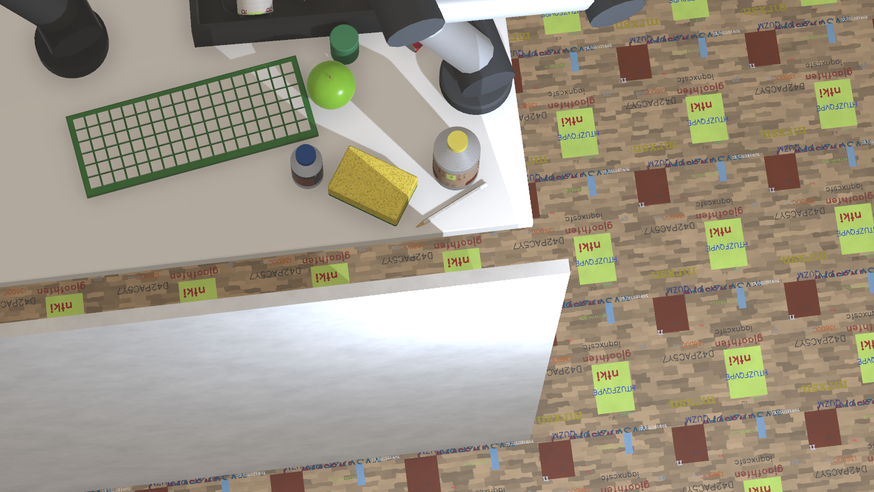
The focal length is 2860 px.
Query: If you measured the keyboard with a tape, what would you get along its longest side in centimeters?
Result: 36 centimetres.
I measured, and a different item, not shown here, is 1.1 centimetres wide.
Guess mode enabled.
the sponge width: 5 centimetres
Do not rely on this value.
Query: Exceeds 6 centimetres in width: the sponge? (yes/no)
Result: Yes.
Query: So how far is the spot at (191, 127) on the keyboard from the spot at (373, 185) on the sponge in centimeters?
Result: 29 centimetres.
